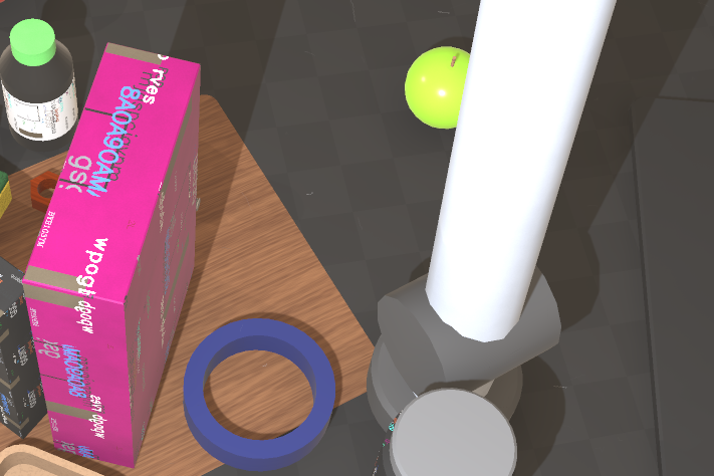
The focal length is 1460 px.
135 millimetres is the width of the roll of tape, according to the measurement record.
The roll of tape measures 135 millimetres across.
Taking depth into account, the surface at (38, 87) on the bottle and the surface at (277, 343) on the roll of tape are 322 millimetres apart.
